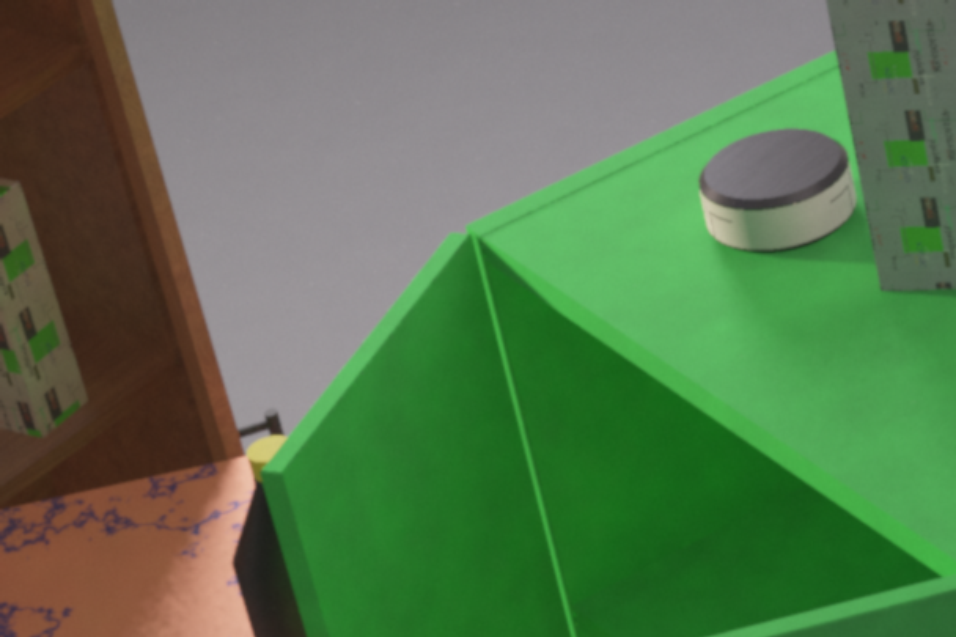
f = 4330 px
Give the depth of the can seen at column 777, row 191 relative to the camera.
2.38 m
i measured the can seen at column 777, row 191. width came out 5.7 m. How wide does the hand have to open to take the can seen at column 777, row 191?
I think there's been a mix-up: it looks like 0.08 m, not 5.7 m.
